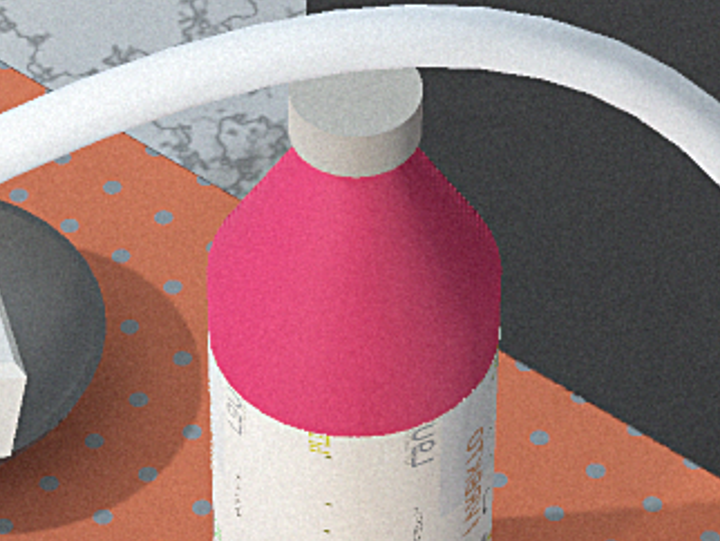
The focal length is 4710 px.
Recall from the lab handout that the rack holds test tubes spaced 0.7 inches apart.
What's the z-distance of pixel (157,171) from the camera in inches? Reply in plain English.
Depth: 51.4 inches.

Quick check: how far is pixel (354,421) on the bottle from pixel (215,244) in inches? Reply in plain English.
~2.1 inches

